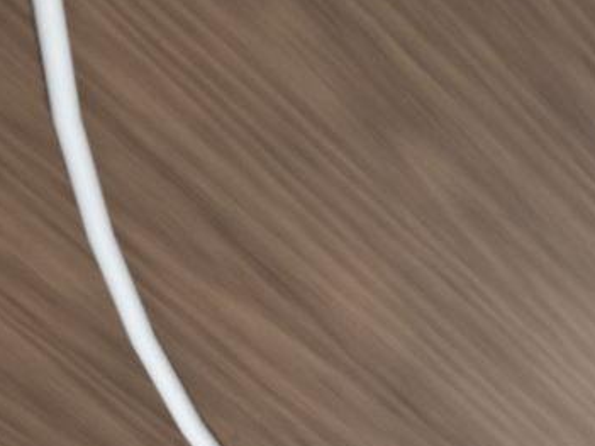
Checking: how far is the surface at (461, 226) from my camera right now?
10 inches
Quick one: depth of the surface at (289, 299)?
10.7 inches
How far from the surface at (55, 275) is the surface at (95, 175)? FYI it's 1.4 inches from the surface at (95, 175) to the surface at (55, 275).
1.4 inches
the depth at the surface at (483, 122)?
9.4 inches
